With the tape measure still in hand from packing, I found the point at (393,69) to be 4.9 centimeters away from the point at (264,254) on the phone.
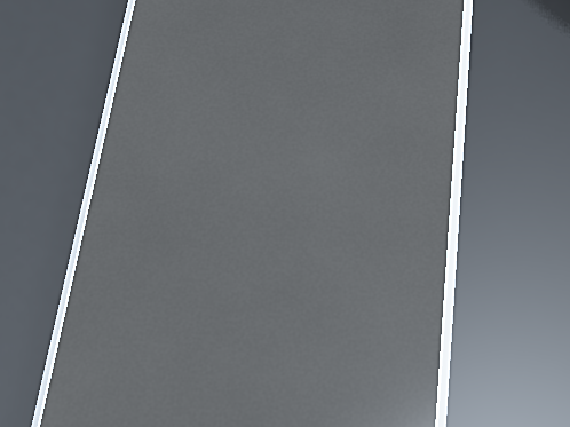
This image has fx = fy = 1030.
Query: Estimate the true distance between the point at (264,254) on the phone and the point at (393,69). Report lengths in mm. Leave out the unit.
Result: 49
